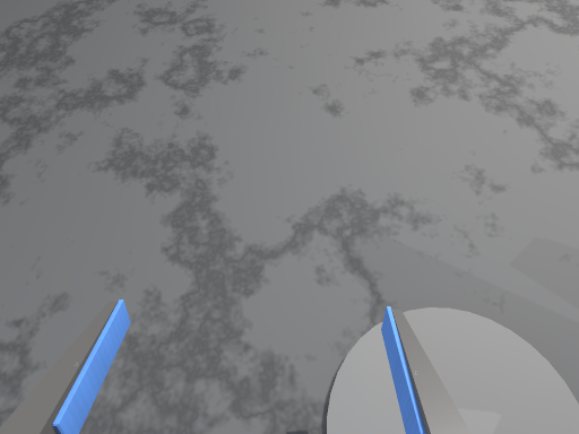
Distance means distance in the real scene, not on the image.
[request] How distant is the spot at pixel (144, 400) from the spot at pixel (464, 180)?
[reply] 7.6 inches
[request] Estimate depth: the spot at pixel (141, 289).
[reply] 7.5 inches
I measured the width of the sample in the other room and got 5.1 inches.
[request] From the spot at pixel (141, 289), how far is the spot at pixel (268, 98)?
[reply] 5.5 inches
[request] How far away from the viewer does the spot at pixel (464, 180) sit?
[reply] 8.1 inches
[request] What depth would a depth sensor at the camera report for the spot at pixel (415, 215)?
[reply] 7.8 inches
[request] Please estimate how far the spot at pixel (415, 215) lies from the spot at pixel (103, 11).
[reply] 11.6 inches
